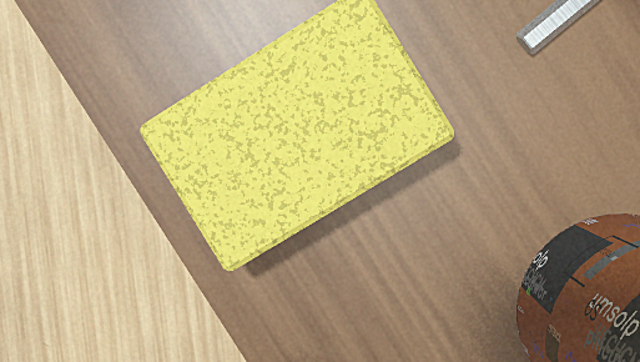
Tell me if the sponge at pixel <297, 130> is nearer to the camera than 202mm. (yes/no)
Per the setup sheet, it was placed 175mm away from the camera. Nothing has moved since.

Yes.

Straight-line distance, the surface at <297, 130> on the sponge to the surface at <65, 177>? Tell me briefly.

I get 85mm.

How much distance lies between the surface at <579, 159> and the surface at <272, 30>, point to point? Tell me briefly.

It comes to 101mm.

